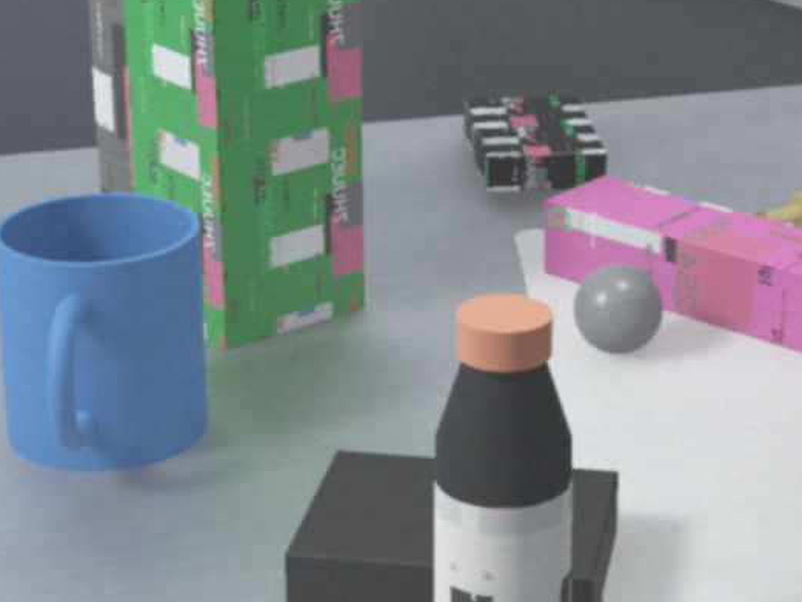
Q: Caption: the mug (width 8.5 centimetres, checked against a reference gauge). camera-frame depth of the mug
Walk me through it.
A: True span = 8.5 cm, as given
Edge pixels: (0, 337), (203, 326)
Apparent span = √((203 − 0)² + (337 − 326)²) = 203 px
Focal length ≈ 2340 px
Depth = focal length × true span / apparent span = 2340 × 8.5 / 203 = 98.0 cm
